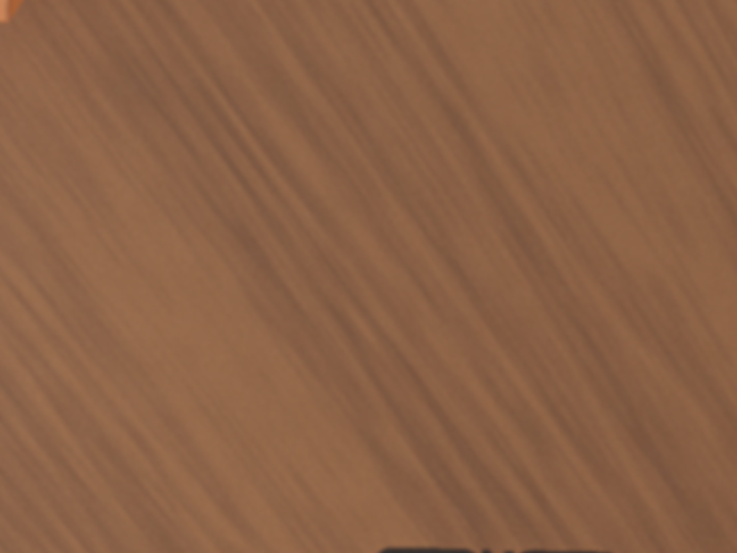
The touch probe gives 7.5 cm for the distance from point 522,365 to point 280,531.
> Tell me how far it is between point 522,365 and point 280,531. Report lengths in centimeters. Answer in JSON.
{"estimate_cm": 7.5}
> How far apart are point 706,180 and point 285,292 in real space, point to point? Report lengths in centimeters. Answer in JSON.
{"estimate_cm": 9.7}
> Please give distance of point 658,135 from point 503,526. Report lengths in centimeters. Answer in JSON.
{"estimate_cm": 10.8}
